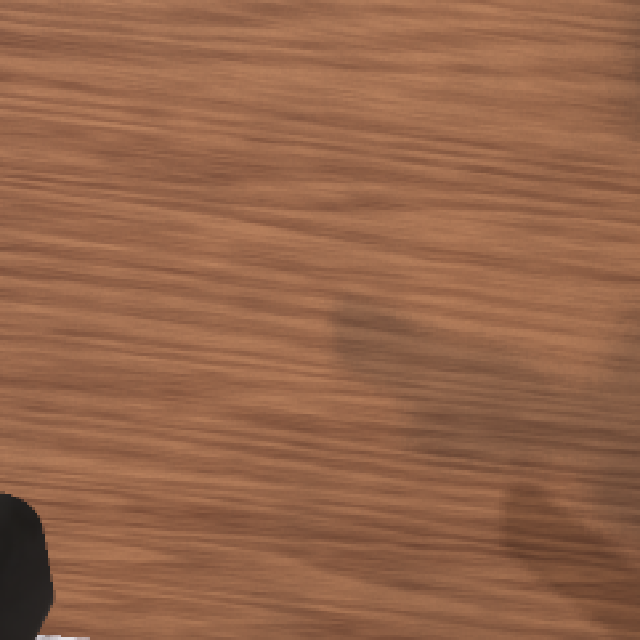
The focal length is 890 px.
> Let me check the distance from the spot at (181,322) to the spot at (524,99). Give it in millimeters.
96
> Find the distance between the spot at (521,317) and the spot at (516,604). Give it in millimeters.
90
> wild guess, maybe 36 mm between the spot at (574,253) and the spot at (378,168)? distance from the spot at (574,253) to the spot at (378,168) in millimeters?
51
